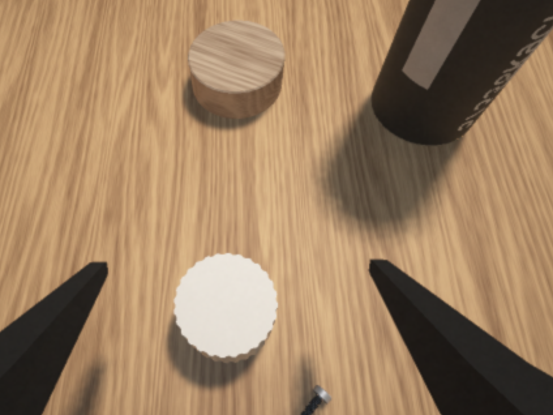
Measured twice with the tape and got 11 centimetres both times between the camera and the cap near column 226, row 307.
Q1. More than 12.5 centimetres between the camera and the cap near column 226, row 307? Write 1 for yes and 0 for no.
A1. 0

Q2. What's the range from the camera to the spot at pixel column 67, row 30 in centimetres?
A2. 17.8 centimetres

